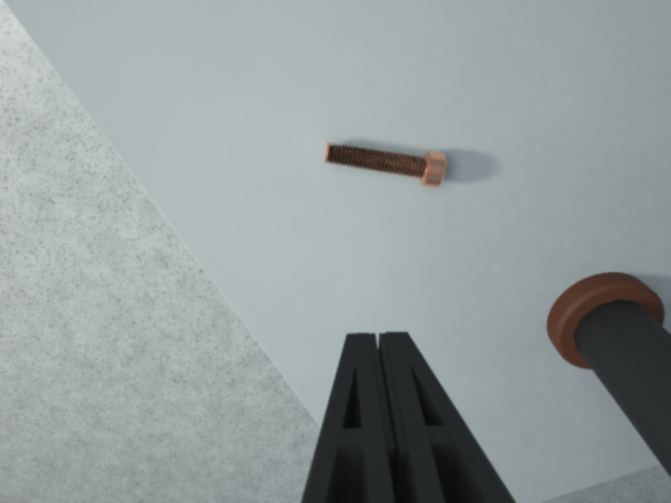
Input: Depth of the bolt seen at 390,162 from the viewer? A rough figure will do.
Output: 0.32 m.
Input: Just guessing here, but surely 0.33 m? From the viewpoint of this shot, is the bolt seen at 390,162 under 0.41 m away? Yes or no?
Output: Yes.
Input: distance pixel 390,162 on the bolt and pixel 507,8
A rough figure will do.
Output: 0.12 m.
